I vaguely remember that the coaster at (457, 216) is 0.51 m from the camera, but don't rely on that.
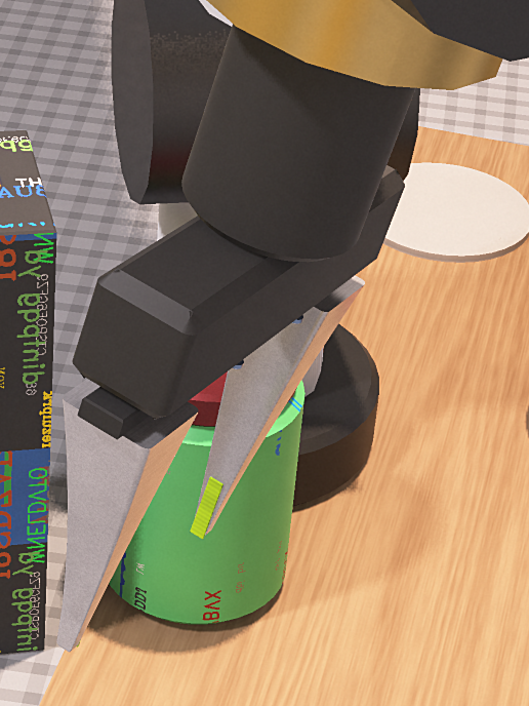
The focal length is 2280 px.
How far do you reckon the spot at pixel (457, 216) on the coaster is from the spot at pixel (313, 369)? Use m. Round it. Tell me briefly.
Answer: It's about 0.23 m.
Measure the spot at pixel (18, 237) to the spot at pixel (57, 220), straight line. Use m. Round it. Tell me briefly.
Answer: 0.38 m or so.
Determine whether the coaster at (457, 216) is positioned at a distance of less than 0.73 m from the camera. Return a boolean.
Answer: False
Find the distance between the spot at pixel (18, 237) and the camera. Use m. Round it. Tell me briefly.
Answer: It's roughly 0.78 m from the lens.
